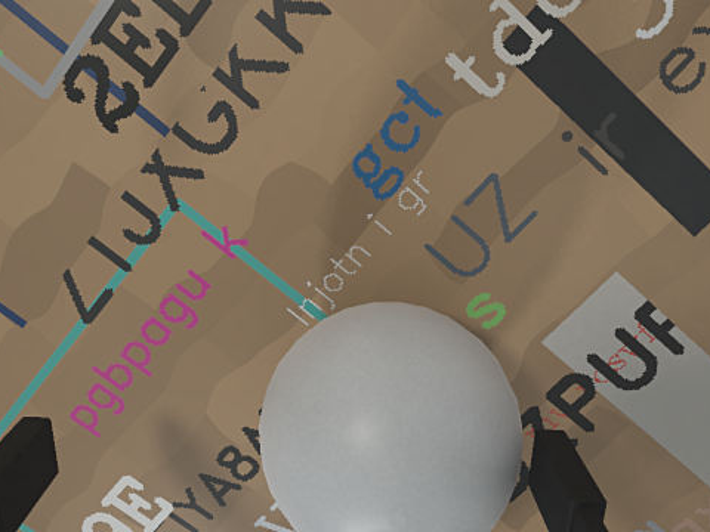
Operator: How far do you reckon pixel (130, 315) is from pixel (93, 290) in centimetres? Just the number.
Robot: 1.1
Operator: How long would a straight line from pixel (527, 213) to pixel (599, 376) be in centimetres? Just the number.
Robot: 4.9
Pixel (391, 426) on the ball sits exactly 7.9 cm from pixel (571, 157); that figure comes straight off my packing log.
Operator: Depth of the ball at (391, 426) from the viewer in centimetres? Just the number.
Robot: 10.6
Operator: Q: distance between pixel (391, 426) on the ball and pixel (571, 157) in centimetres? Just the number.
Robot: 7.9
